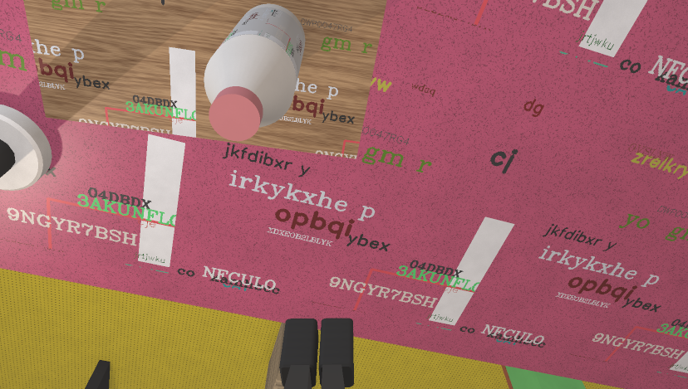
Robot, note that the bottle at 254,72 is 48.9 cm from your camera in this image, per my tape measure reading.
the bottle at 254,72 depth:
48.9 cm
